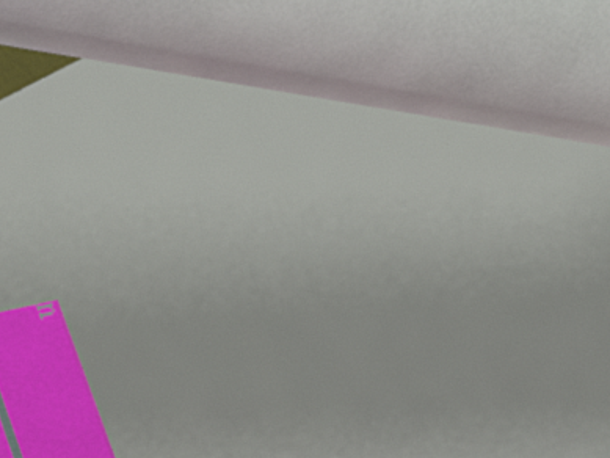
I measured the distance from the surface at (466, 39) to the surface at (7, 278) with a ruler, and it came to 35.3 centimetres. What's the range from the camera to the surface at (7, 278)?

97 centimetres

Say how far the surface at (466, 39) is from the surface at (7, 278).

35.3 centimetres

